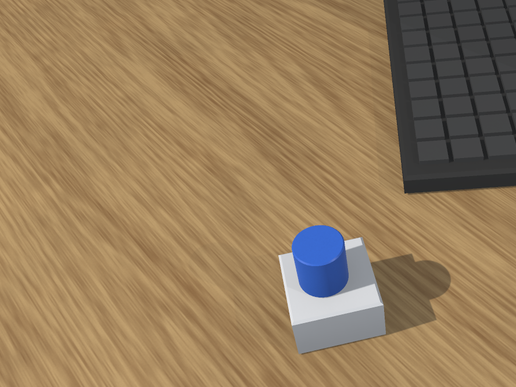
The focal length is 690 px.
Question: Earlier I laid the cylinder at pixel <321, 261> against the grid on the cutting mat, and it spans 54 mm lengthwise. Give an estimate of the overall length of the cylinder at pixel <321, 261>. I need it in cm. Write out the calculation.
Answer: Actual span ~ 5.4 cm, as given
So the length is 5.4 cm.
